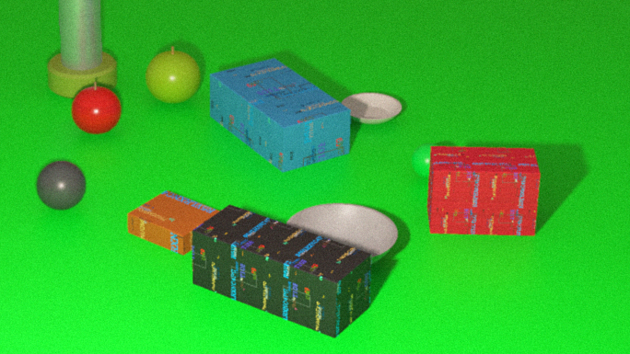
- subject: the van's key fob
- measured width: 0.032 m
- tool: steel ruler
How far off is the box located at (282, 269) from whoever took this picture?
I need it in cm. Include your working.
Real size ~ 9.2 cm
Edge pixels: (265, 311), (295, 227)
Size in pixels = sqrt((295 - 265)**2 + (311 - 227)**2) = 89 px
Focal length ~ 1610 px
Depth = focal length * real size / size in pixels = 1610 * 9.2 / 89 = 166.4 cm
